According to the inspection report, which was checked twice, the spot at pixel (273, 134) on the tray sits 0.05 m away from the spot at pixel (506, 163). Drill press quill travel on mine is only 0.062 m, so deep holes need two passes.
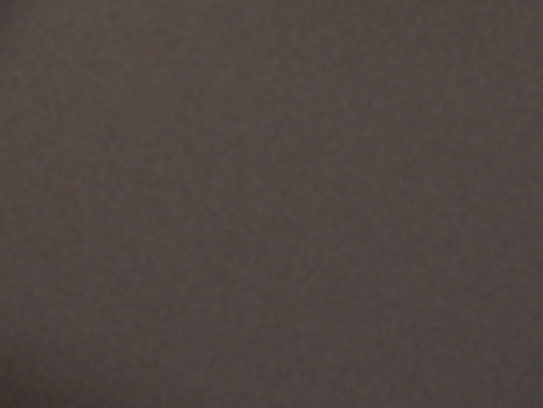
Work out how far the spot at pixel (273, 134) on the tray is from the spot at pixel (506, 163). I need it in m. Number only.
0.05
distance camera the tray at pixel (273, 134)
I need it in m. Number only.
0.233
